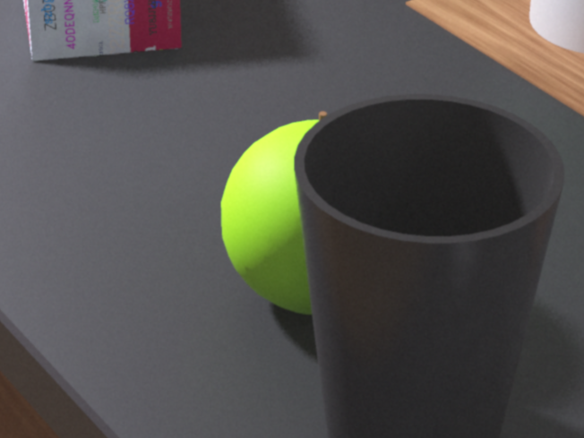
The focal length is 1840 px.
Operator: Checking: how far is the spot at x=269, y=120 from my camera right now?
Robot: Along the camera's viewing axis, the spot at x=269, y=120 is 73.2cm out.
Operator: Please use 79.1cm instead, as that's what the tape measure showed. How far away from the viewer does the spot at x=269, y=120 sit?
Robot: The distance from the camera to the spot at x=269, y=120 is 79.1cm.
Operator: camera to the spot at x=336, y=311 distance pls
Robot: The depth of the spot at x=336, y=311 is 56.9cm.
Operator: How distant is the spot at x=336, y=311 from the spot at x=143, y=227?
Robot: From the spot at x=143, y=227 to the spot at x=336, y=311 it is 17.4cm.
